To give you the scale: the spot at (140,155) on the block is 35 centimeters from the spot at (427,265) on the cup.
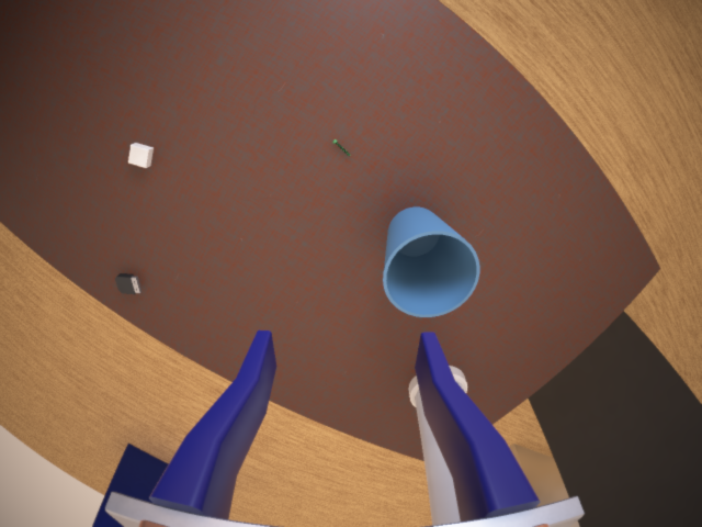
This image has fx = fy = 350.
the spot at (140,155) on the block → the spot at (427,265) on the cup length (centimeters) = 35
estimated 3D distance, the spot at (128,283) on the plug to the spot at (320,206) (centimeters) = 29.2
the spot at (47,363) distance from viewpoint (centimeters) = 162.8
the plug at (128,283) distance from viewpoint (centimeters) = 41.6
